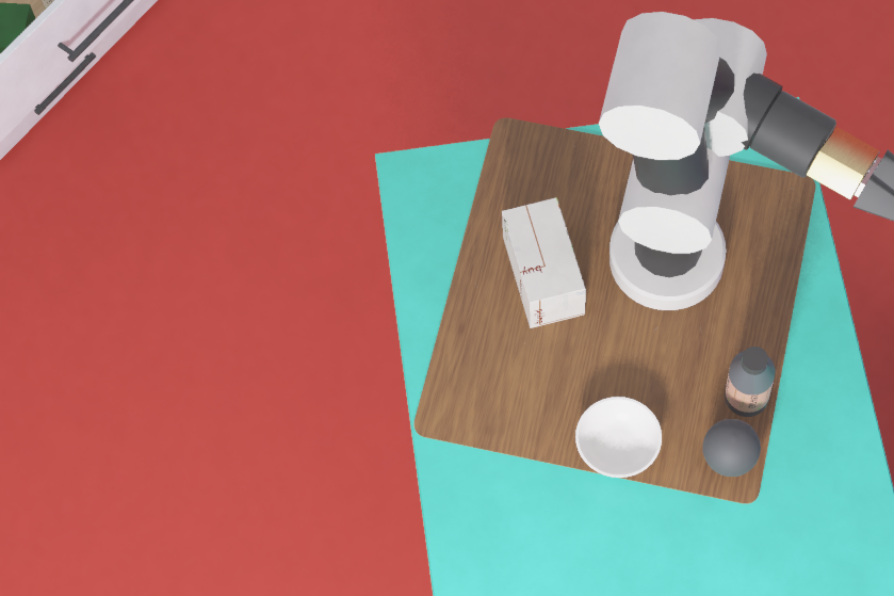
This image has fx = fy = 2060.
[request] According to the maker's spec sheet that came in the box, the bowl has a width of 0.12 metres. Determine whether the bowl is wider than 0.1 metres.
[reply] Yes
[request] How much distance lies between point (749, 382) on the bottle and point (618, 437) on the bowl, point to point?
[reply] Approximately 0.22 metres
